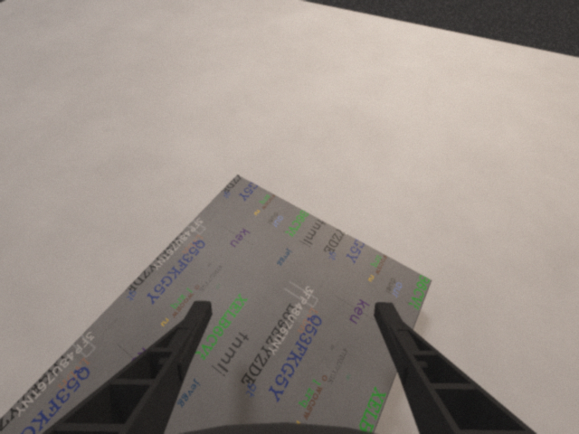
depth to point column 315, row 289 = 6.4 inches.
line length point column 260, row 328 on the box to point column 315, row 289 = 1.5 inches.
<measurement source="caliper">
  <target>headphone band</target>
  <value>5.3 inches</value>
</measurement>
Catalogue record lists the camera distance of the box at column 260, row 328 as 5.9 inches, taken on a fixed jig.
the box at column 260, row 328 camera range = 5.9 inches.
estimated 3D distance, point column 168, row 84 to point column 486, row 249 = 14.2 inches.
